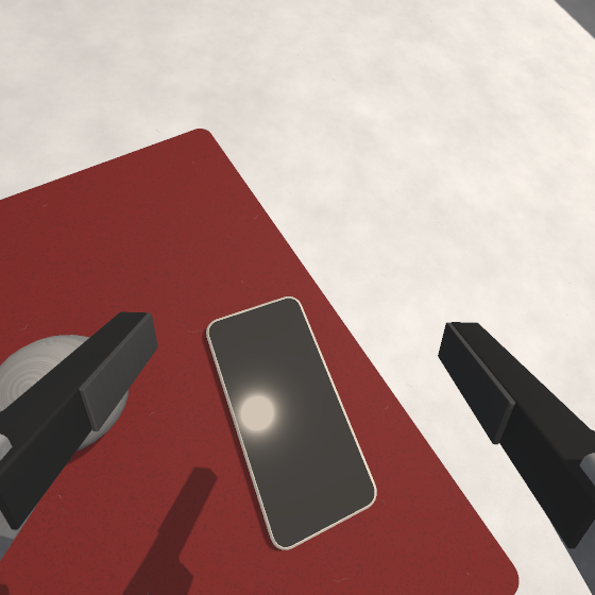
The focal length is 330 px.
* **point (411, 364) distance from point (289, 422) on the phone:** 4.2 inches
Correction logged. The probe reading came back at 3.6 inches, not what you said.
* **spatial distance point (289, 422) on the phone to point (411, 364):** 3.6 inches
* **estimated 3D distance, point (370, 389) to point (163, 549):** 5.6 inches
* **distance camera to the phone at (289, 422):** 7.5 inches
